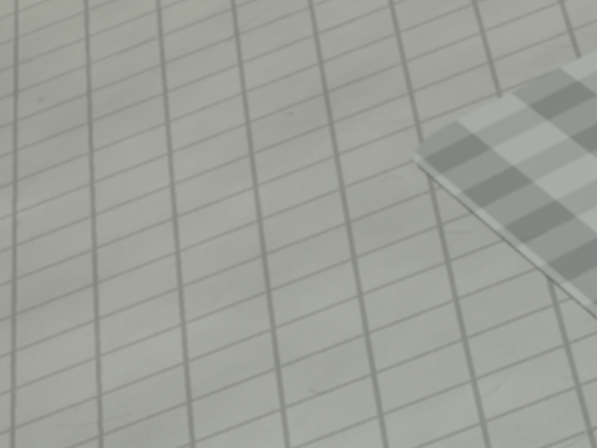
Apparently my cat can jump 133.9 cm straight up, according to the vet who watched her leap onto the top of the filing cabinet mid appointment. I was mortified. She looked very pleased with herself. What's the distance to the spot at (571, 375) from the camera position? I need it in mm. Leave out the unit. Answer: 902
